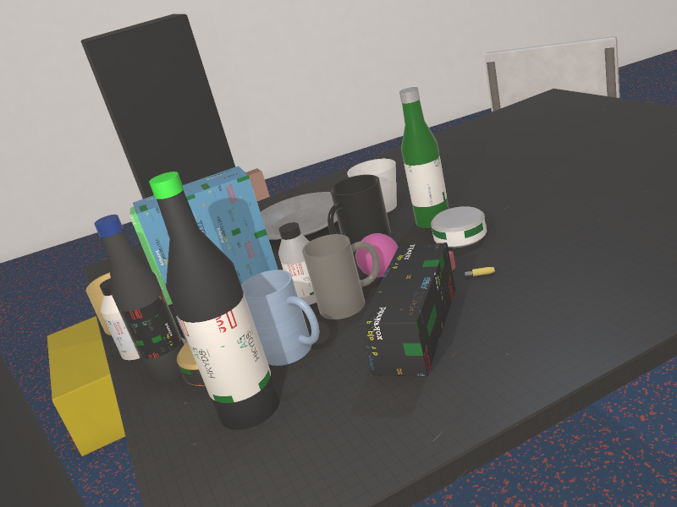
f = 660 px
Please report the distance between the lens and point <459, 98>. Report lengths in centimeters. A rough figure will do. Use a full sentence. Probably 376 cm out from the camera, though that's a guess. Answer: In camera coordinates, point <459, 98> has a depth of 451 cm.
